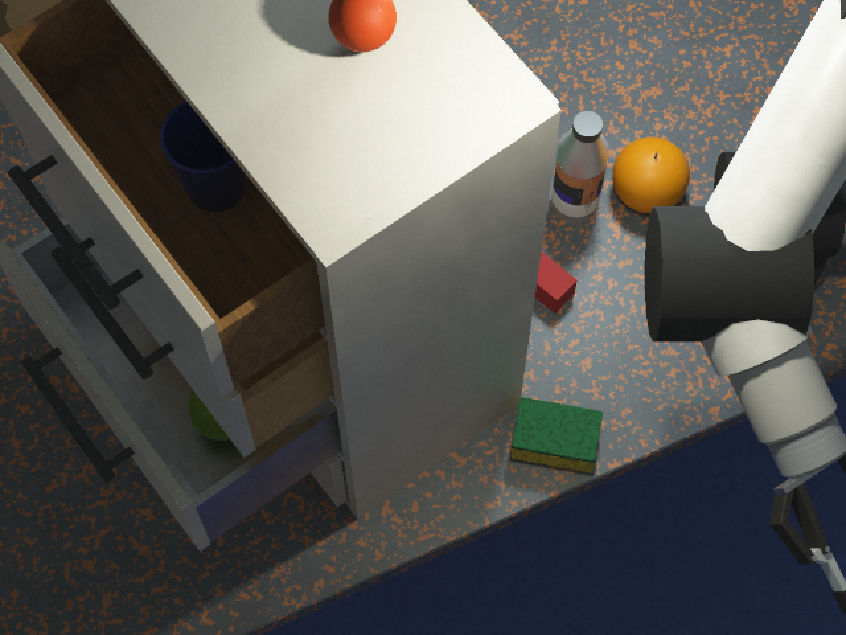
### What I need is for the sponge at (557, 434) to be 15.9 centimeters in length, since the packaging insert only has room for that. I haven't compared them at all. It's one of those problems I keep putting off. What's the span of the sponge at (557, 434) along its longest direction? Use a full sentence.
The longest visible dimension of the sponge at (557, 434) is 8.6 centimeters.

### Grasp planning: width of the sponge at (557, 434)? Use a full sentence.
Width-wise, the sponge at (557, 434) comes in at 6.1 centimeters.

